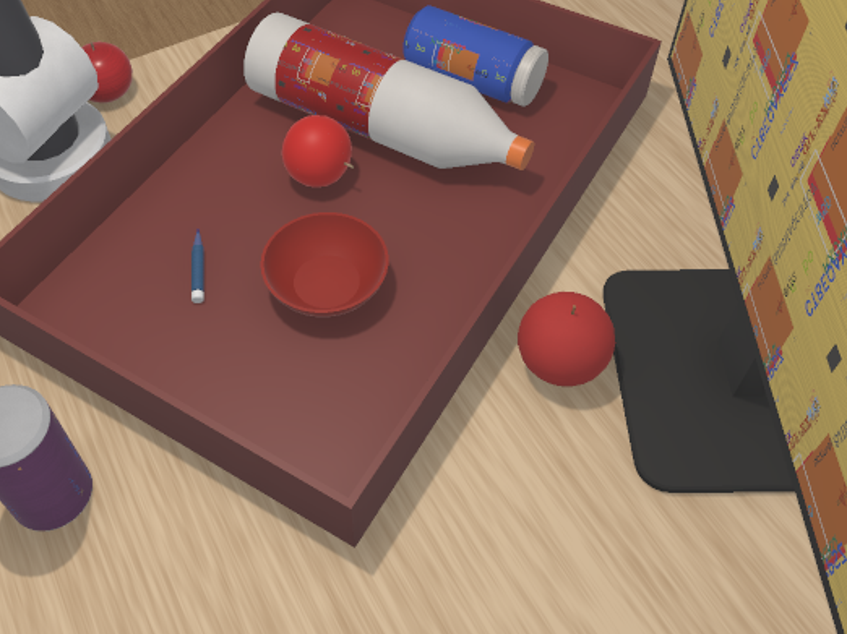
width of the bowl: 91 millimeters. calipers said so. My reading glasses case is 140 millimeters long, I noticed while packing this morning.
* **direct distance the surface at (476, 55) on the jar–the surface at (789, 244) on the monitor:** 341 millimeters
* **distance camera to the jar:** 762 millimeters
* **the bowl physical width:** 91 millimeters
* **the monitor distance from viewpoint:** 501 millimeters
